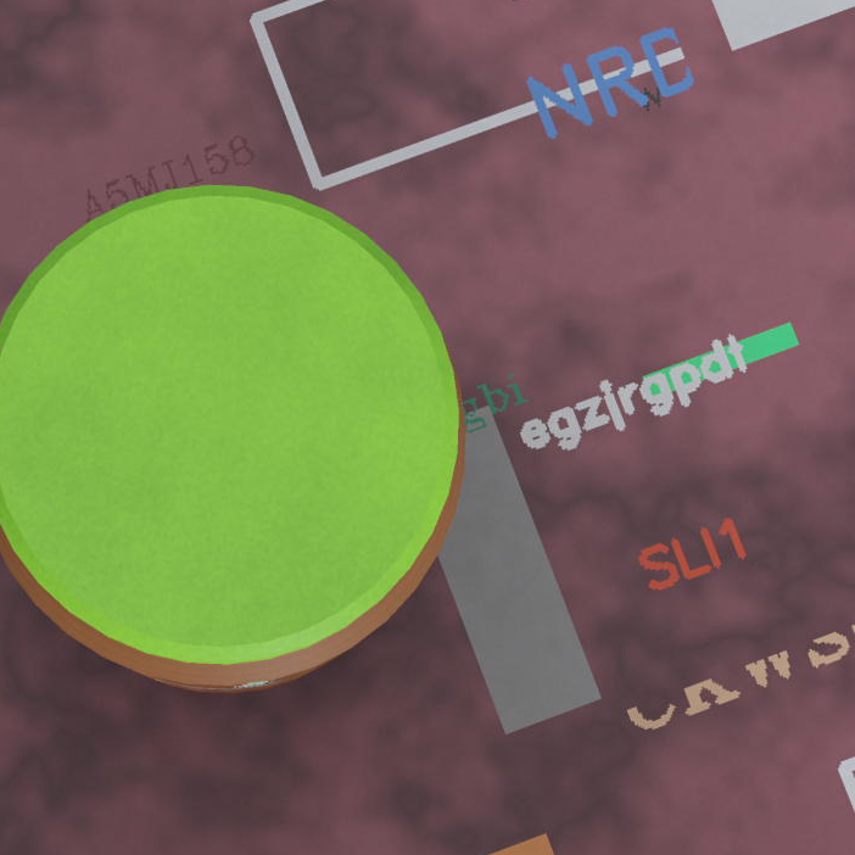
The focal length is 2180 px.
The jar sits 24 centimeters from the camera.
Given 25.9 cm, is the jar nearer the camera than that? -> Yes
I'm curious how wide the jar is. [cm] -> 5.7 cm
